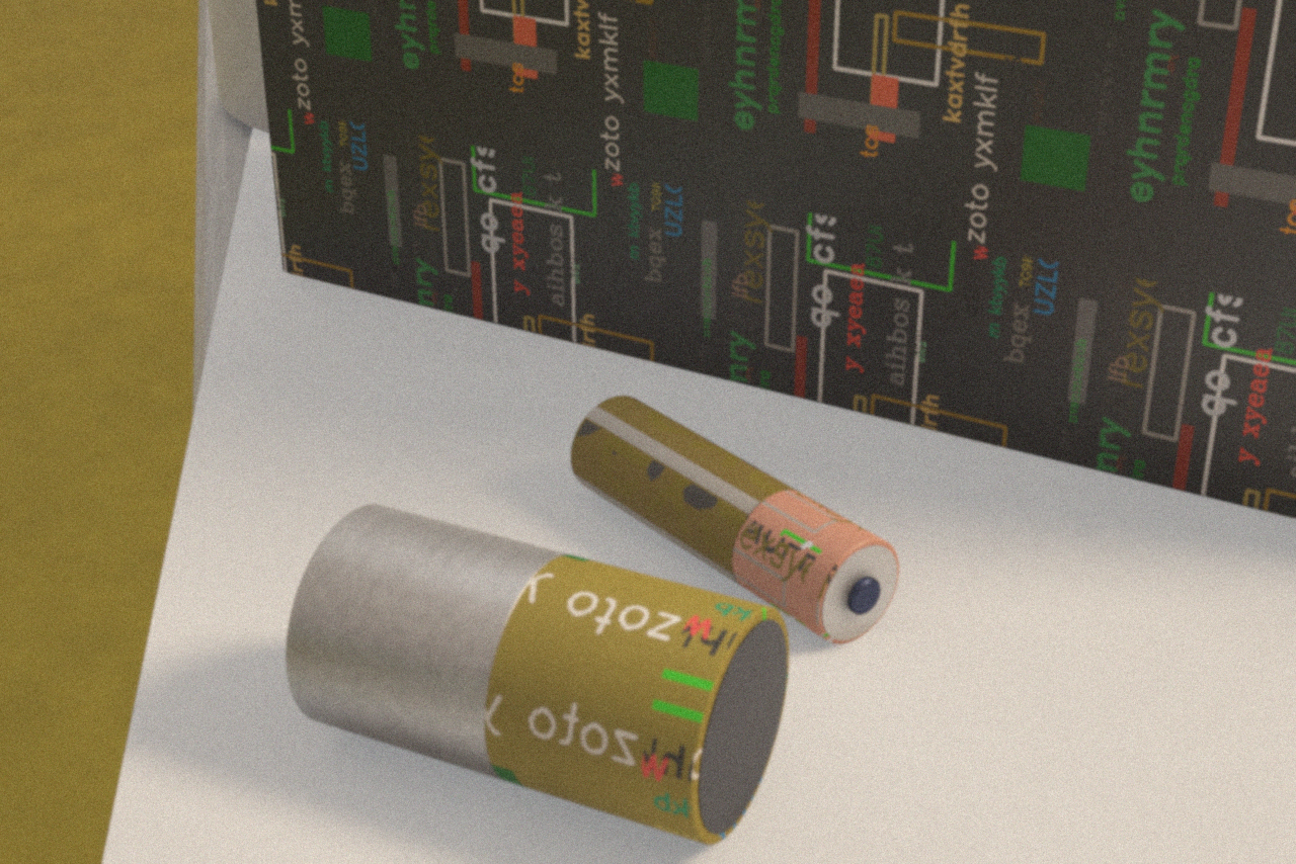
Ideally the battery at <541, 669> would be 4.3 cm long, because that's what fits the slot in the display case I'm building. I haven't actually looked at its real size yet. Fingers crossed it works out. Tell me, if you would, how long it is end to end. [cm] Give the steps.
Depth ≈ 21.5 cm
Endpoints: (296, 593), (776, 737)
Size in pixels = sqrt((776 - 296)^2 + (737 - 593)^2) = 501 px
Focal length ≈ 1960 px
Physical size = depth * size in pixels / focal length = 21.5 * 501 / 1960 = 5.5 cm
